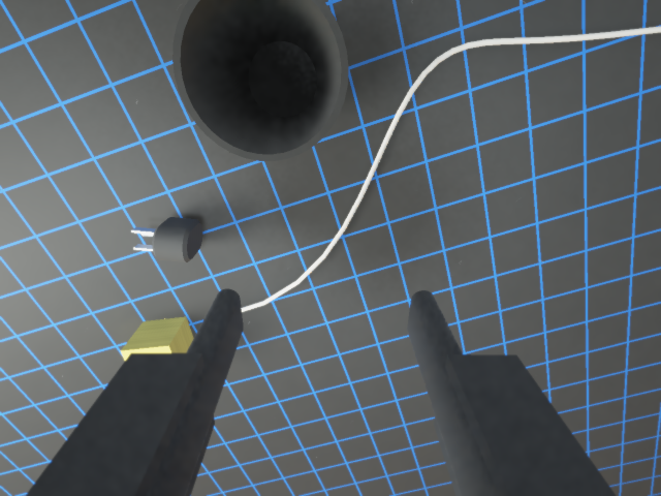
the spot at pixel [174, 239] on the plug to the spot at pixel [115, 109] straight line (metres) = 0.09
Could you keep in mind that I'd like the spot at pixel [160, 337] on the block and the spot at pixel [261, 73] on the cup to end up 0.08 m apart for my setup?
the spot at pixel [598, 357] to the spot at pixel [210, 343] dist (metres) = 0.37
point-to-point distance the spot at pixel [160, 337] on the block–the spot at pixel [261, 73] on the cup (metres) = 0.21
